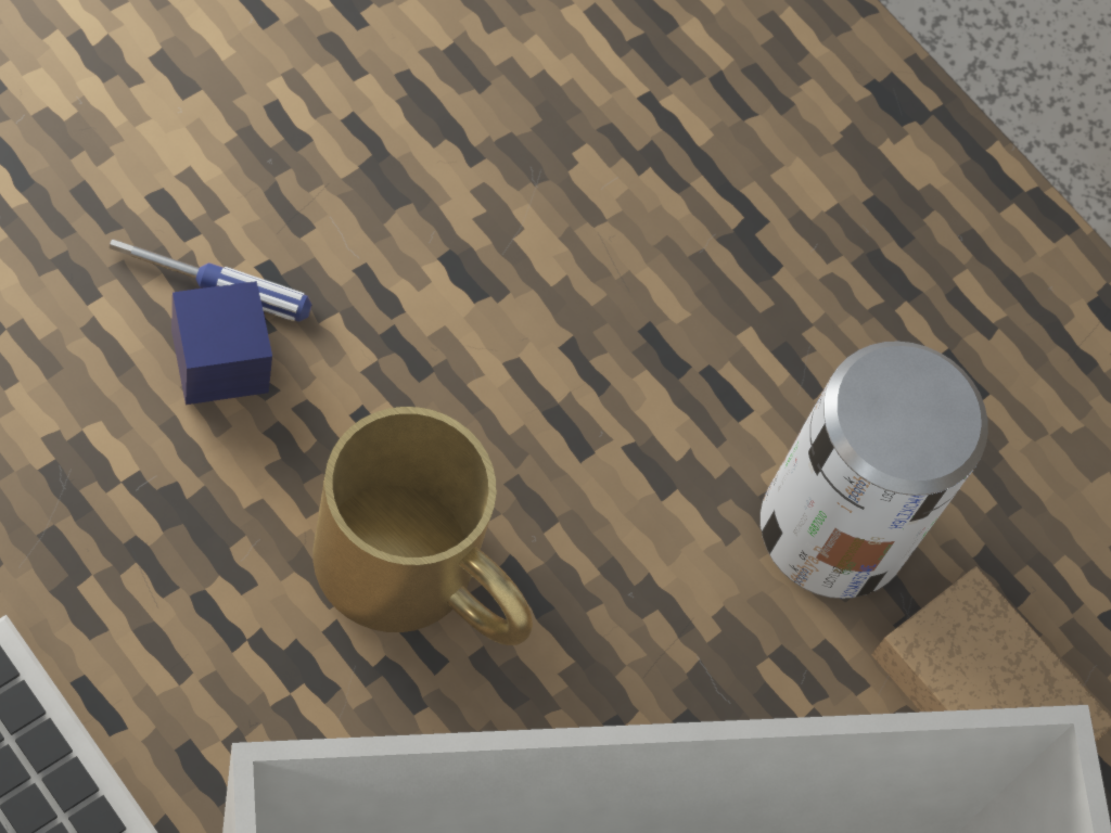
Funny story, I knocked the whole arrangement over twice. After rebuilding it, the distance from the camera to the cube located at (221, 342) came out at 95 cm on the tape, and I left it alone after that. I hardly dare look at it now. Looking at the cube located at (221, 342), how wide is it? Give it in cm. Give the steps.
Depth ≈ 95.0 cm (given)
Edge pixels: (175, 349), (267, 335)
Apparent size = √((267 - 175)² + (349 - 335)²) = 93 px
Focal length ≈ 2530 px
Physical size = depth × apparent size / focal length = 95.0 × 93 / 2530 = 3.5 cm
